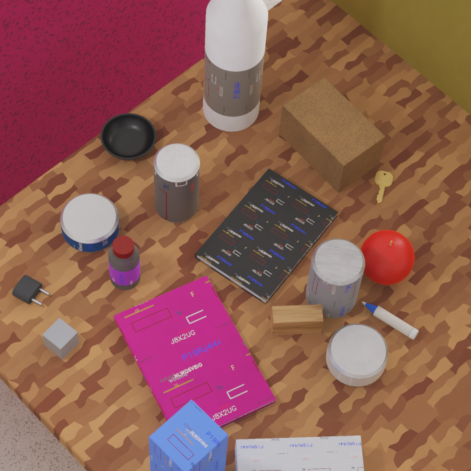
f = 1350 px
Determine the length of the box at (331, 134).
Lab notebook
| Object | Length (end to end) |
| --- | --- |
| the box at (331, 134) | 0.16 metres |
0.16 metres, going by the figure you gave.
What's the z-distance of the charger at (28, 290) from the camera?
It's 1.92 metres away.
